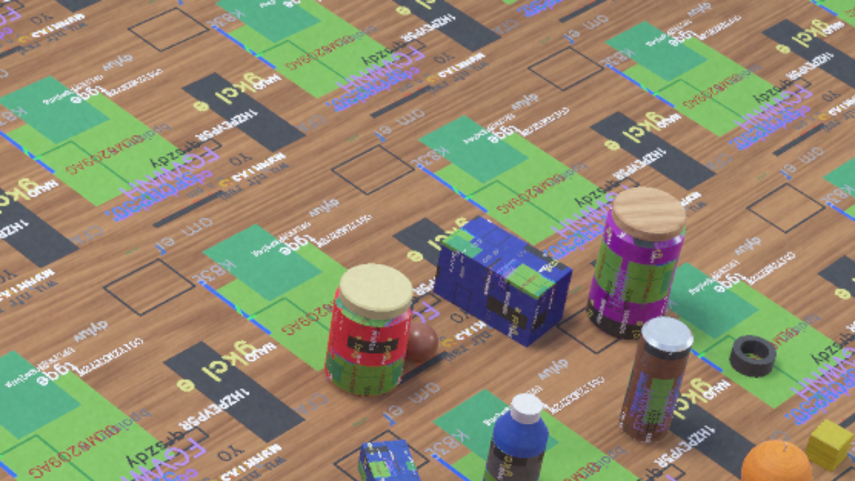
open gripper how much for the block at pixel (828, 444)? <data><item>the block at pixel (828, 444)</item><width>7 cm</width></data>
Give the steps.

True span = 7.0 cm (your figure)
There's nothing to calculate: the width is 7.0 cm.
